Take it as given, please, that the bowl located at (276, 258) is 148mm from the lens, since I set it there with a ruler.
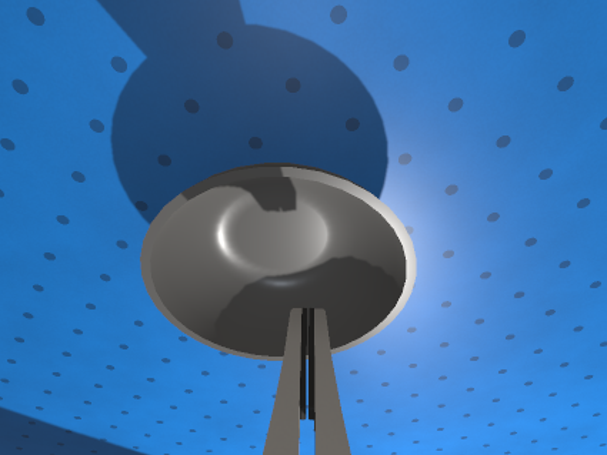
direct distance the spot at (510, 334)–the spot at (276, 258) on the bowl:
125mm
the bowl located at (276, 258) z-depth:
148mm
